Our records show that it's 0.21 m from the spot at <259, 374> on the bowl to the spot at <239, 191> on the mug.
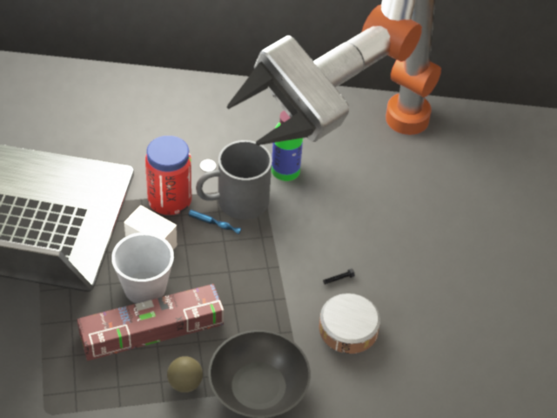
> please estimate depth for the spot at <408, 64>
1.31 m
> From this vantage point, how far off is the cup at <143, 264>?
1.23 m
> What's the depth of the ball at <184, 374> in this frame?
1.12 m
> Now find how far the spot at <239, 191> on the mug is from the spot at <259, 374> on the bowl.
0.21 m
